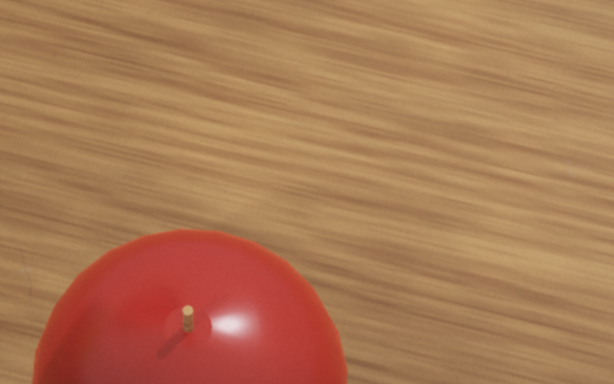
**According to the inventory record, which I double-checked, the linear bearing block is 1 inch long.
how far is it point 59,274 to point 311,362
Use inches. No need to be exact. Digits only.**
4

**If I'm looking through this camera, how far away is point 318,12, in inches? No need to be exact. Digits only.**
28

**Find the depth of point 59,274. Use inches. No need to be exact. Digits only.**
26

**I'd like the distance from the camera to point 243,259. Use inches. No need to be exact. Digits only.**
23

